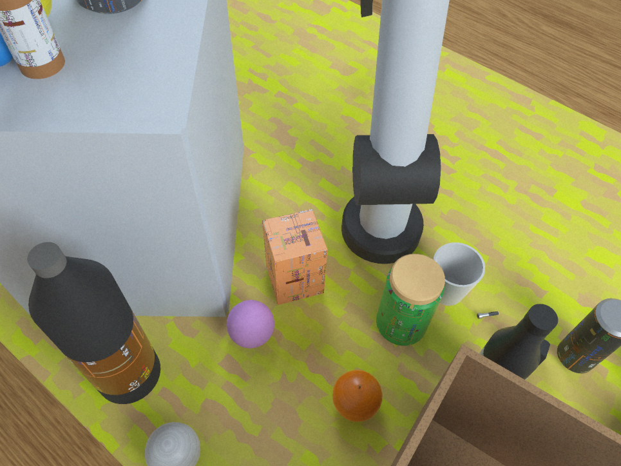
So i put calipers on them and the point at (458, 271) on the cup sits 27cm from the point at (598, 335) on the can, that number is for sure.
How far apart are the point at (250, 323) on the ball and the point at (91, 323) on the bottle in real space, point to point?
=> roughly 30cm
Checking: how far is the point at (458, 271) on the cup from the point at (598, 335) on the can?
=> 27cm
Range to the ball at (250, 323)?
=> roughly 95.9cm
